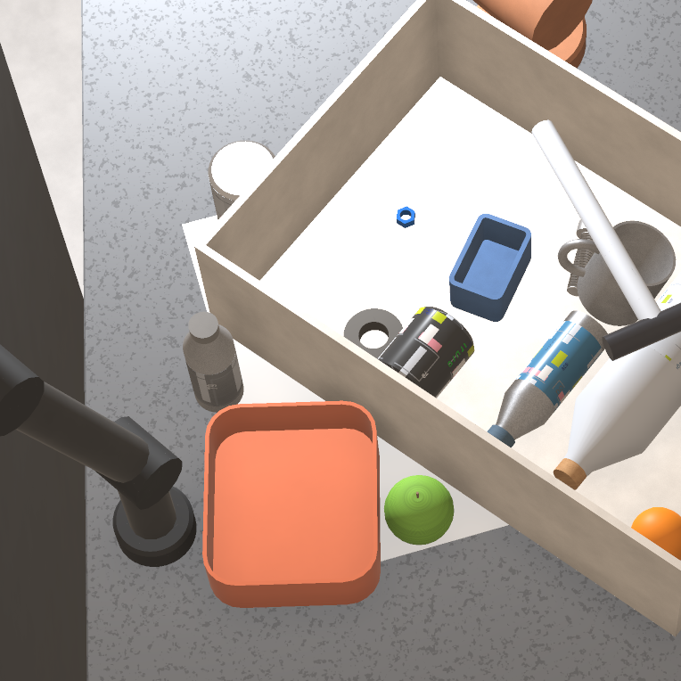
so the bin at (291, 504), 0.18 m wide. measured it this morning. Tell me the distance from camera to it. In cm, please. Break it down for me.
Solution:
Actual size = 18.0 cm (as stated)
Edge pixels: (203, 505), (379, 503)
Size in the image = √((379 - 203)² + (505 - 503)²) = 176 px
Focal length ≈ 2600 px
Distance from the camera = focal length · actual size / size in the image = 2600 · 18.0 / 176 = 265.9 cm
